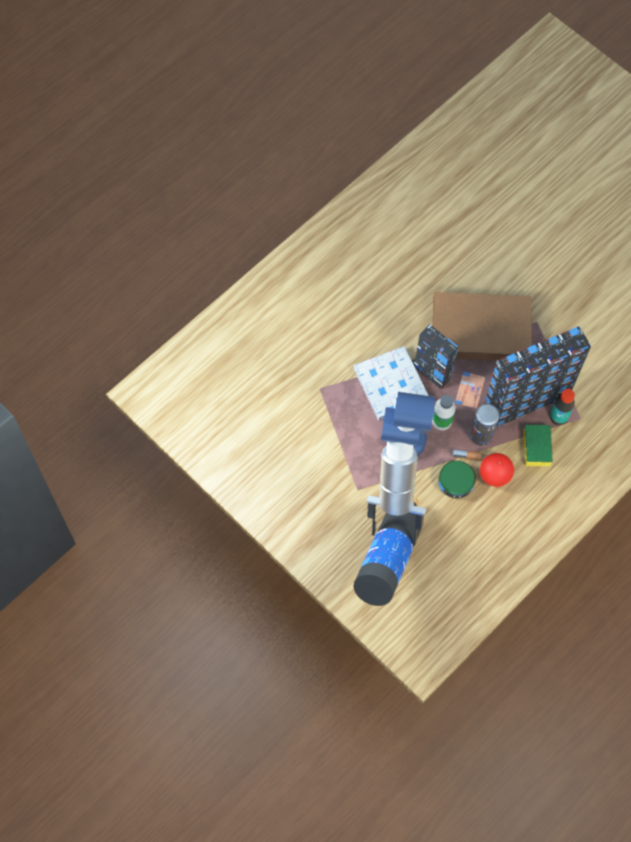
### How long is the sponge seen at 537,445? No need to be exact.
10 centimeters.

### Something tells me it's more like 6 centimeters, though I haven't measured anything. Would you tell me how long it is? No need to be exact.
10 centimeters.

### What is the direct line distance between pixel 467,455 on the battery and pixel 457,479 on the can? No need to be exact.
7 centimeters.

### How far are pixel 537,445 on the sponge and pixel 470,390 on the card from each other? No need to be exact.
22 centimeters.

